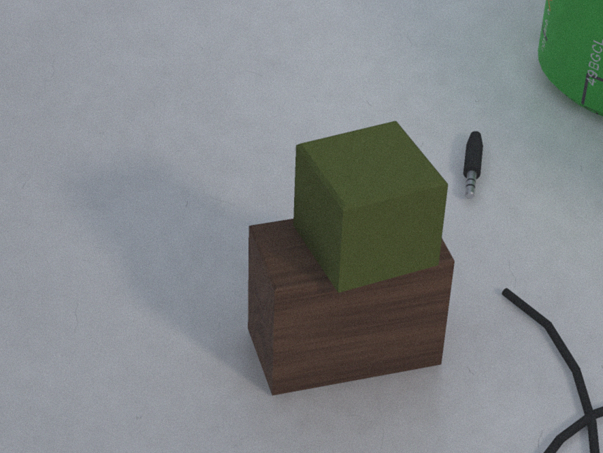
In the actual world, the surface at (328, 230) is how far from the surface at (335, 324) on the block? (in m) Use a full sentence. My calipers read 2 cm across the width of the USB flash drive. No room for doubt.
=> The 3D distance between the surface at (335, 324) on the block and the surface at (328, 230) comes to 0.038 m.
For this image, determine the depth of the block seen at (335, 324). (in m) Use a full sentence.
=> Measured from the camera, the block seen at (335, 324) is 0.448 m away.
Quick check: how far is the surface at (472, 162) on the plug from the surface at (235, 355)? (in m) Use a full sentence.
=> In the real scene, the surface at (472, 162) on the plug and the surface at (235, 355) are separated by 0.131 m, point to point.
